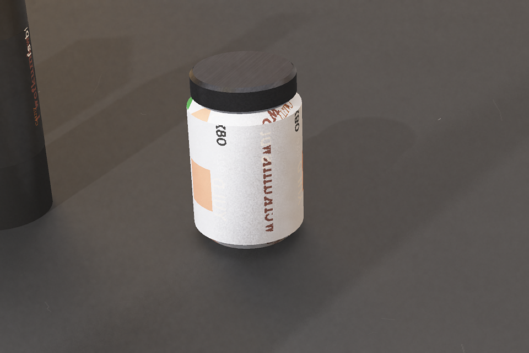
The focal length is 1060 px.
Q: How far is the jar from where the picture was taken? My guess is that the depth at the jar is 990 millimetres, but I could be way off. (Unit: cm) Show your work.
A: Physical span ~ 6.2 cm
Edge pixels: (190, 150), (302, 148)
Span in the image = sqrt((302 - 190)**2 + (150 - 148)**2) = 112 px
Depth = focal length * physical span / span in the image = 1060 * 6.2 / 112 = 58.7 cm
